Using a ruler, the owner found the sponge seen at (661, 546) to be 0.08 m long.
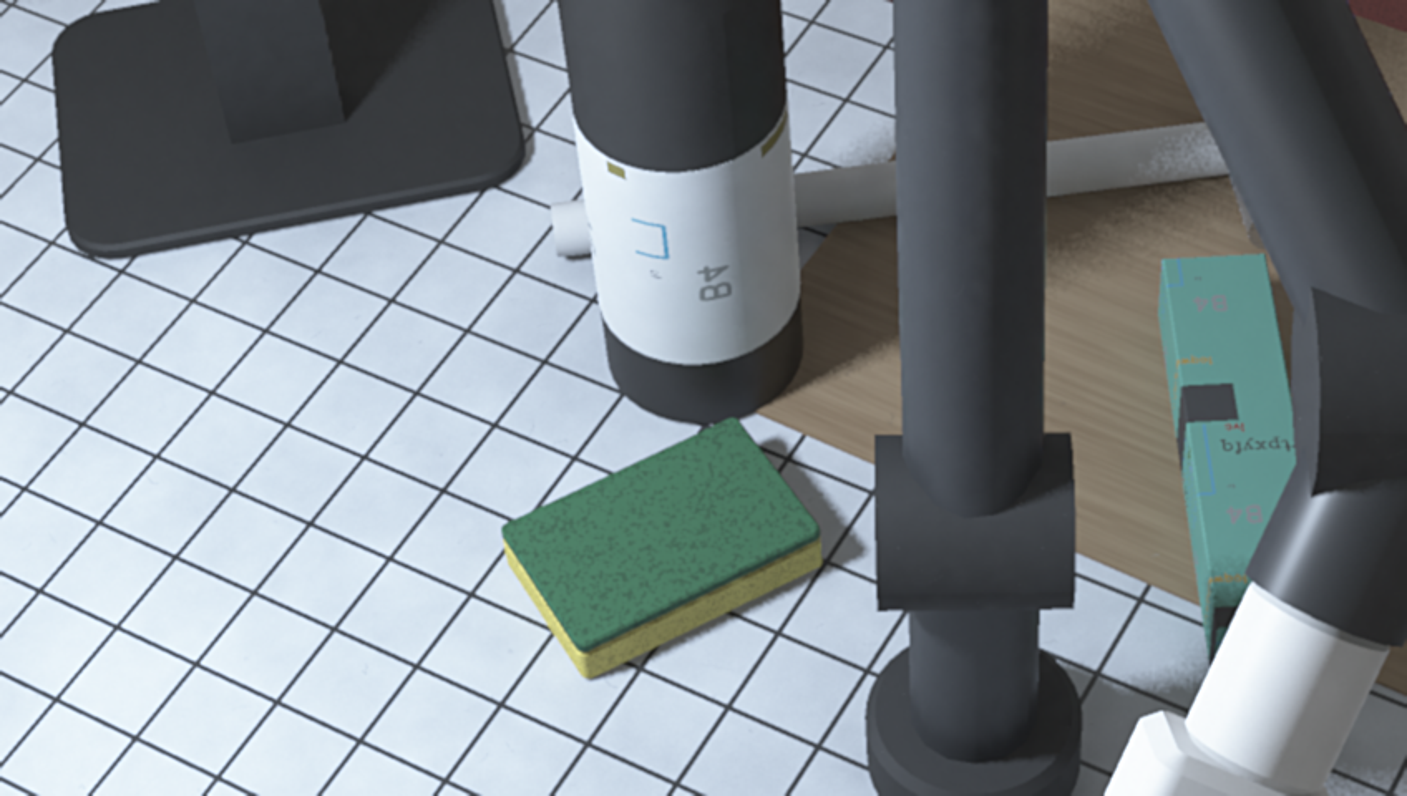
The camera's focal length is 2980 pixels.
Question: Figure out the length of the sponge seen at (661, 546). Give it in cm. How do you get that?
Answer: Actual size = 8.0 cm (as stated)
Answer: 8.0 cm
